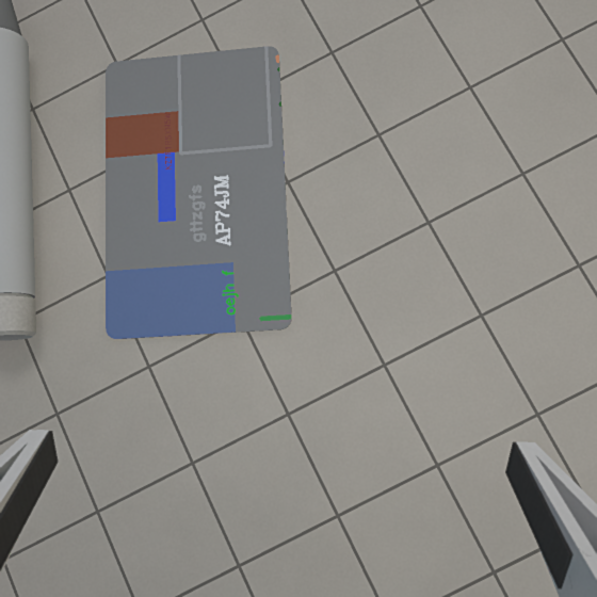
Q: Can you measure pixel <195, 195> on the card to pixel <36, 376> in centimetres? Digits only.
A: 7
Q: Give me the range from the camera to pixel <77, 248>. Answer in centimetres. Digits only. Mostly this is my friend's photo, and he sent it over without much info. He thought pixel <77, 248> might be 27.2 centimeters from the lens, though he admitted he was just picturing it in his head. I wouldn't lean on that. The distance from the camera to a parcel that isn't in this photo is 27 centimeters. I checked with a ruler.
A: 17.5
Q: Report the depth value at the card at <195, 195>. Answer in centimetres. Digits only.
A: 17.3
